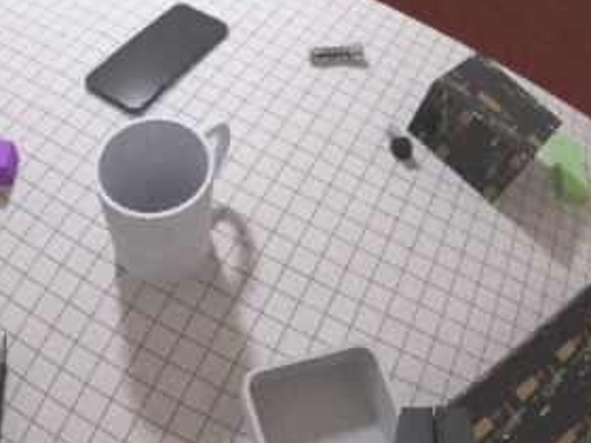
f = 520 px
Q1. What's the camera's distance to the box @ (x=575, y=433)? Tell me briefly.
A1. Roughly 31.5cm.

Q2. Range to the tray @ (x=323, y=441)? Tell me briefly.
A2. Around 32cm.

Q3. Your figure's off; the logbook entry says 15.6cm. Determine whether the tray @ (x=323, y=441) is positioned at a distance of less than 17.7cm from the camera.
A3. yes

